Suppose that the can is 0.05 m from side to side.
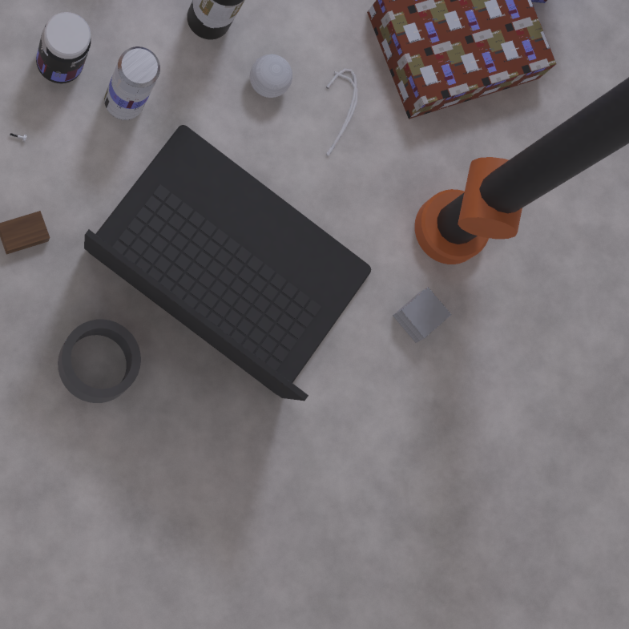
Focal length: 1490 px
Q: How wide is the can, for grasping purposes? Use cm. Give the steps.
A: Physical span: about 5.0 cm (from the question)
So the width is 5.0 cm.
